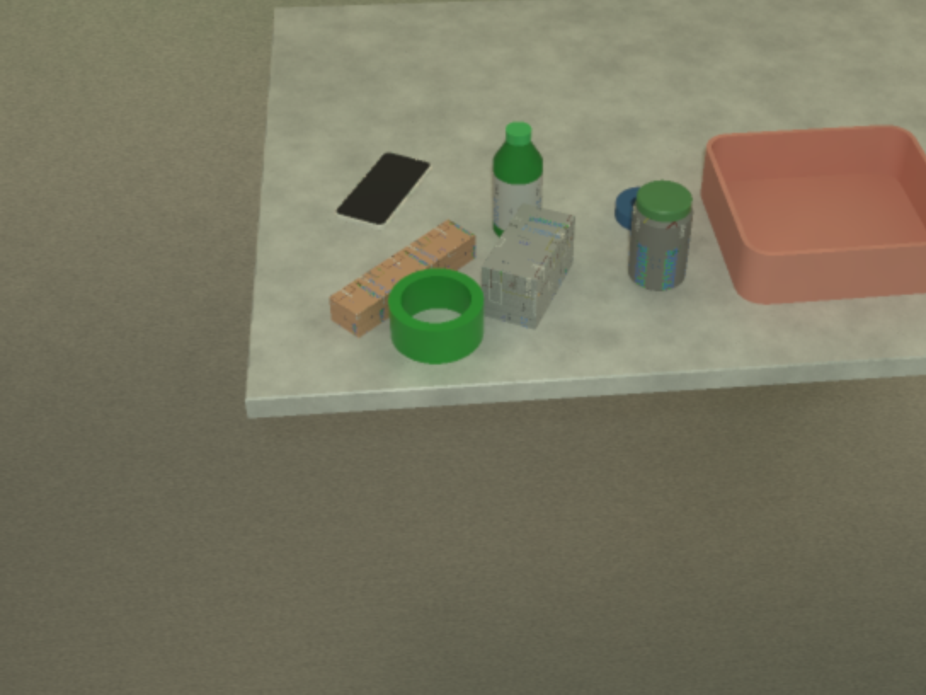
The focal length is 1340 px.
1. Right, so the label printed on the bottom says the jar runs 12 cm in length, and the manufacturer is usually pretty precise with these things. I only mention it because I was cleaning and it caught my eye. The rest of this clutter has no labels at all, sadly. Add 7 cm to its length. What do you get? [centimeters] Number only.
19
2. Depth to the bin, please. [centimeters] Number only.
159
